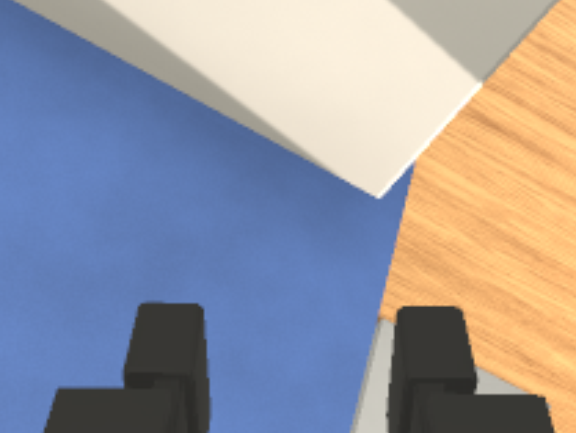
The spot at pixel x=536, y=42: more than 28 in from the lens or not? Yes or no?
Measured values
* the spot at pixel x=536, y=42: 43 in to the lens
Yes
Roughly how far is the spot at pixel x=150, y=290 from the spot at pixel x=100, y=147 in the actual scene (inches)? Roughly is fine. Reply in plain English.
The vector from the spot at pixel x=150, y=290 to the spot at pixel x=100, y=147 has a length of 2 in.
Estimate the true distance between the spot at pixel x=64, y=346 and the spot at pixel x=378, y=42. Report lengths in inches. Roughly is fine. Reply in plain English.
In the real scene, the spot at pixel x=64, y=346 and the spot at pixel x=378, y=42 are separated by 4 in, point to point.
